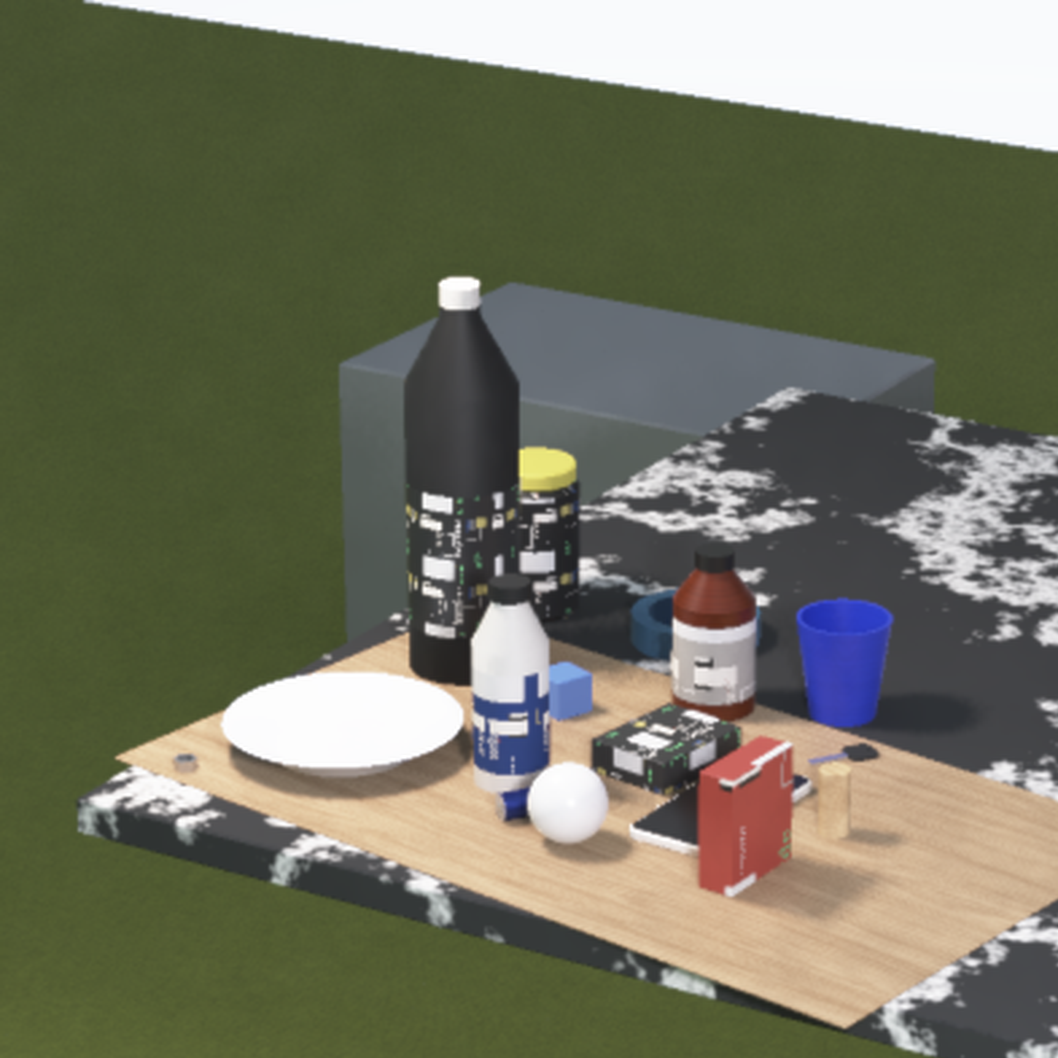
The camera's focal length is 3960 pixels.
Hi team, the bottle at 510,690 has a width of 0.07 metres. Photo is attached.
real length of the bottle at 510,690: 0.21 metres
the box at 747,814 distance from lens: 3.52 metres
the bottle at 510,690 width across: 0.07 metres
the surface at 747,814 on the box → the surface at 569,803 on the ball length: 0.17 metres
